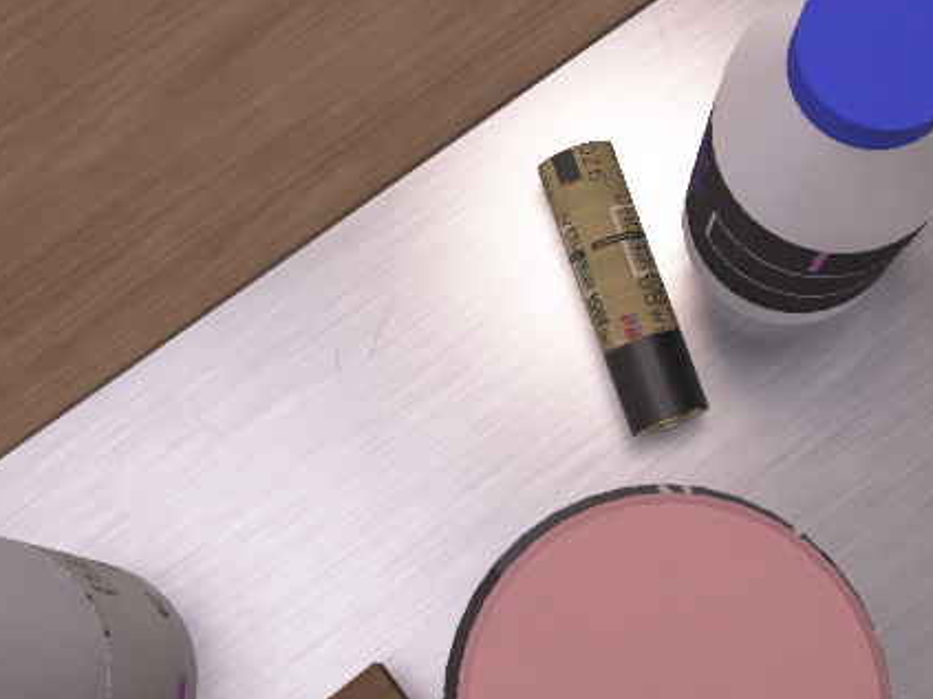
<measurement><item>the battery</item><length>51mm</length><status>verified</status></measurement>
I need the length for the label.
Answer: I'll go with the given 51mm.
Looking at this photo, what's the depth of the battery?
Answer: It's 337mm away.
